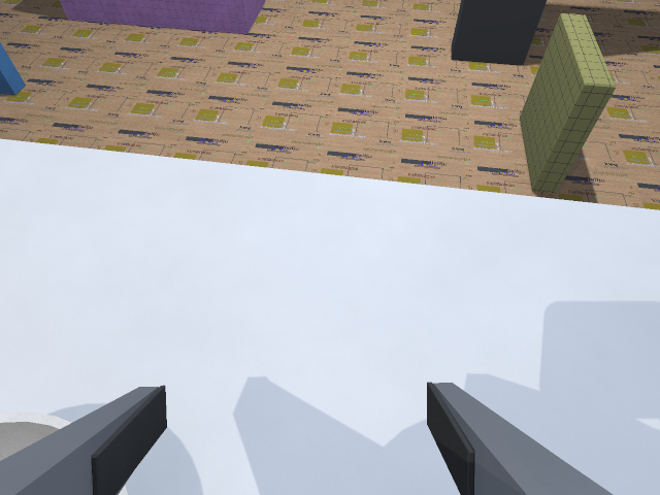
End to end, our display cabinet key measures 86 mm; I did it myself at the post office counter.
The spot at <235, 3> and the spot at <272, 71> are 363 mm apart.
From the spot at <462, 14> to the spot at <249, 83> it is 844 mm.
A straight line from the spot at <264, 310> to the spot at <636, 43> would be 2345 mm long.
